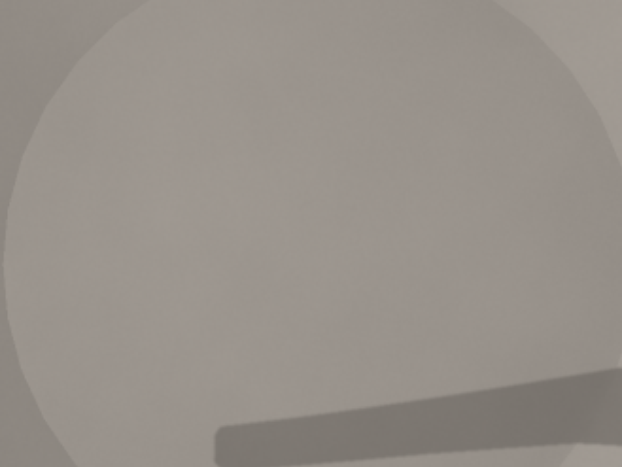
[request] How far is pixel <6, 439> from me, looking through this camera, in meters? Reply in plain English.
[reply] Approximately 0.122 metres.
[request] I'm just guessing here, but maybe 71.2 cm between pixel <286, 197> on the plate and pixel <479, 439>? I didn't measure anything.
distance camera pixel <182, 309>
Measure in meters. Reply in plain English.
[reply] Its depth is about 0.126 metres.
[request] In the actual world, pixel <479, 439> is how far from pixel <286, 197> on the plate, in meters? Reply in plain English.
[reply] 0.059 metres
